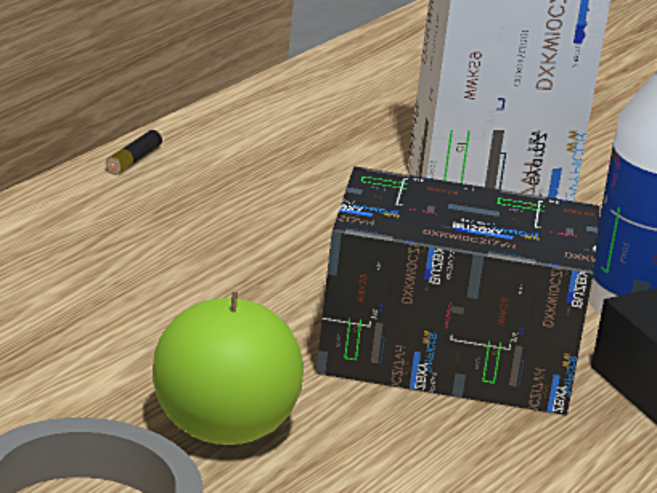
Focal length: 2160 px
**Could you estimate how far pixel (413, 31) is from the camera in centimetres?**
141.8 centimeters

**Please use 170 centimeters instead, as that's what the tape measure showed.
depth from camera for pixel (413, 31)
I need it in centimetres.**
170 centimeters

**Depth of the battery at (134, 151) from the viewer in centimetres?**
144.2 centimeters

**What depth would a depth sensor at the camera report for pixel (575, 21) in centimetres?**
139.6 centimeters

